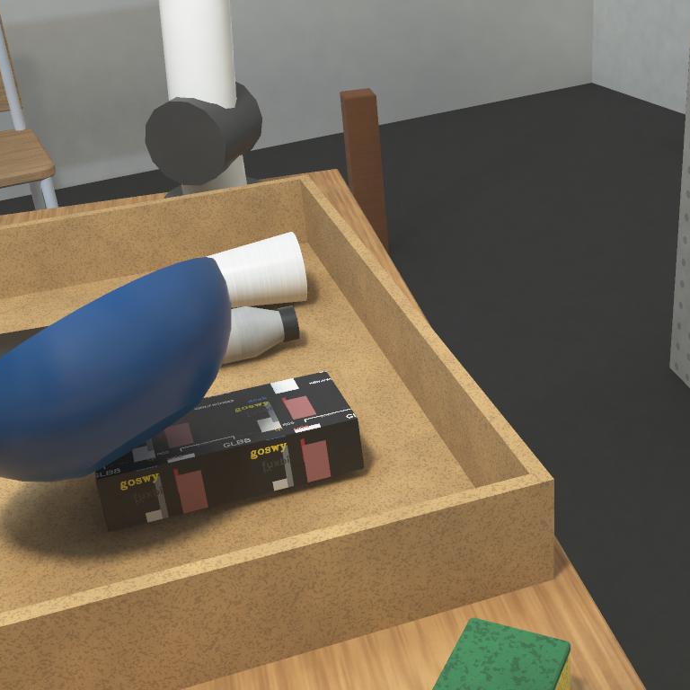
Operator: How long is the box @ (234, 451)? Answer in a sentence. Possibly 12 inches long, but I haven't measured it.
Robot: I'd put the box @ (234, 451) at 6.9 inches.
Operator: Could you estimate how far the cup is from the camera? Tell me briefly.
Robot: 37 inches from the camera.
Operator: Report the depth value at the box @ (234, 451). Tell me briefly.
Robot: Approximately 27 inches.
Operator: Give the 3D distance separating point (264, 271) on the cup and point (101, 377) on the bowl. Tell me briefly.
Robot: About 15.3 inches.
